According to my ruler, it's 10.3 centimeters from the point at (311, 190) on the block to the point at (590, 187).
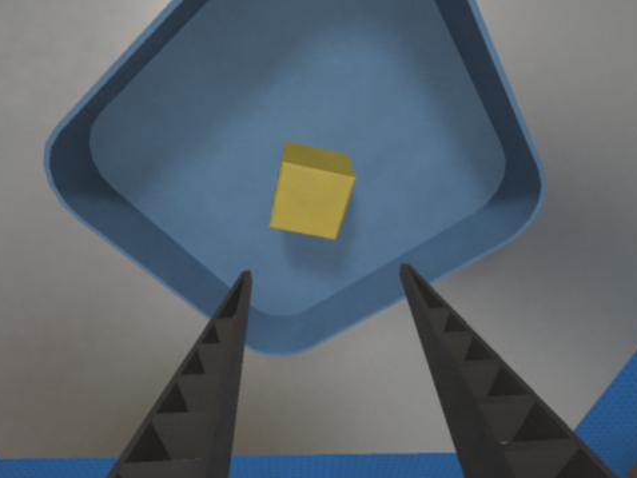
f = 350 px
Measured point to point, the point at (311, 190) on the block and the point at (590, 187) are 10.3 centimeters apart.
